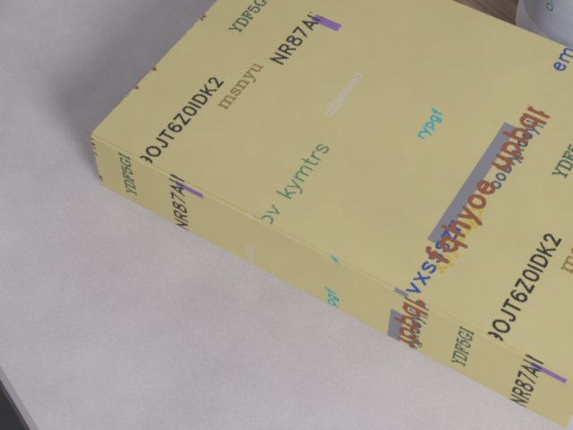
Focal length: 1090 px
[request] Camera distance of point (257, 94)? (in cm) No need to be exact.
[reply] around 37 centimetres
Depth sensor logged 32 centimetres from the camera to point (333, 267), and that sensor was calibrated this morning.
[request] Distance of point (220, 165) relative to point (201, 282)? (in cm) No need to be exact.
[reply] around 4 centimetres
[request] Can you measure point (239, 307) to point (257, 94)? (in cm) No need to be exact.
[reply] around 7 centimetres
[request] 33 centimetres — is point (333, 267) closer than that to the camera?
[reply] yes
